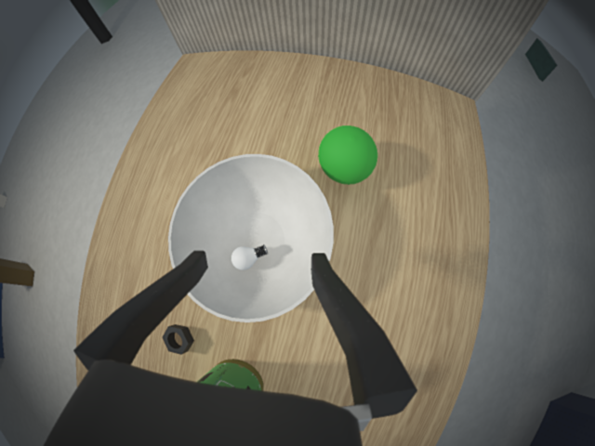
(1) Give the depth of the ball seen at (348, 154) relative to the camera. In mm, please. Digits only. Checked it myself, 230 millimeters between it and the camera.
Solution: 230
